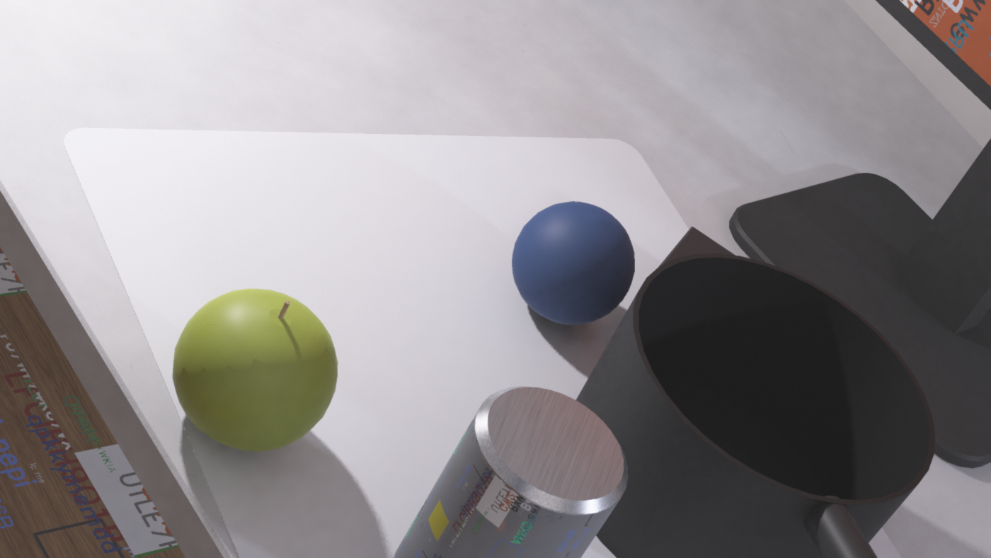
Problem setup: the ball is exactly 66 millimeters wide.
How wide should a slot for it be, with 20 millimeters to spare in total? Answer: 86 millimeters.
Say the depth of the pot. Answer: Around 1198 millimeters.
